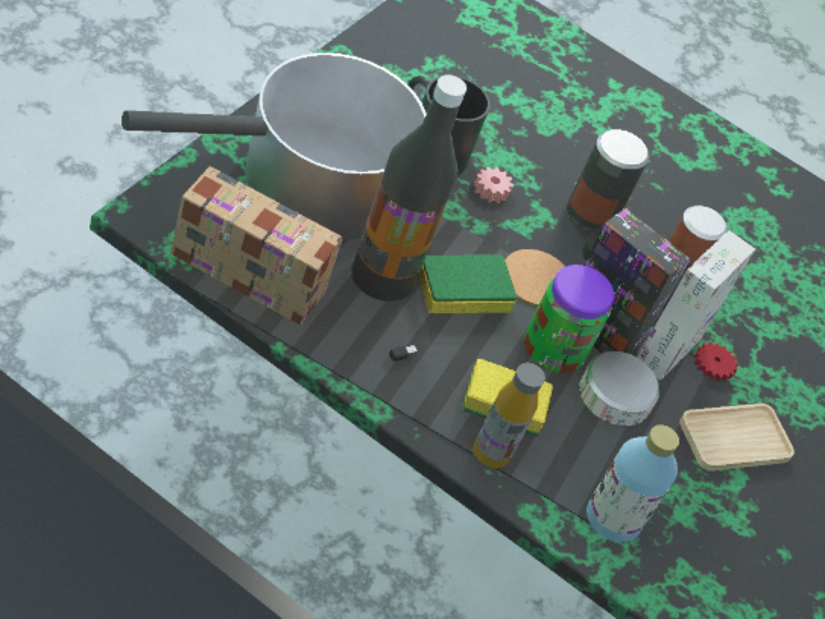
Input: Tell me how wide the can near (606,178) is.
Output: Approx. 6 cm
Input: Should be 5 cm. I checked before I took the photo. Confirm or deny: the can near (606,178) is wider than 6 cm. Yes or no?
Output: No
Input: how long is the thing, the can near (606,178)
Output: Approx. 10 cm
